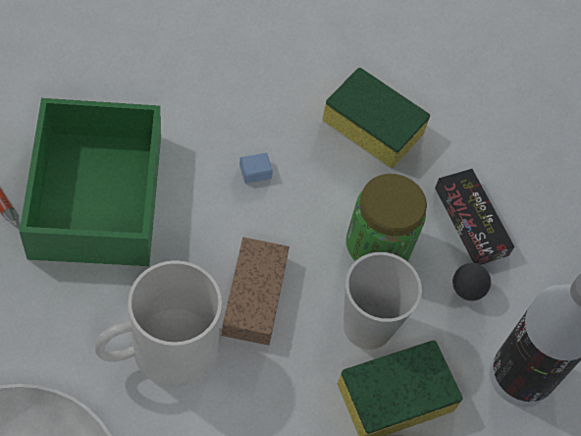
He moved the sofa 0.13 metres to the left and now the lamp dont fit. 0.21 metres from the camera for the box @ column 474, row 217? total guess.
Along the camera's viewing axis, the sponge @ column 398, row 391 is 0.977 metres out.
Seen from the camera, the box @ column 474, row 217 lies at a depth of 1.098 metres.
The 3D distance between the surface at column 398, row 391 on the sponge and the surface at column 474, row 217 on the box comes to 0.227 metres.
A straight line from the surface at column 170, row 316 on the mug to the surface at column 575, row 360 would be 0.396 metres long.
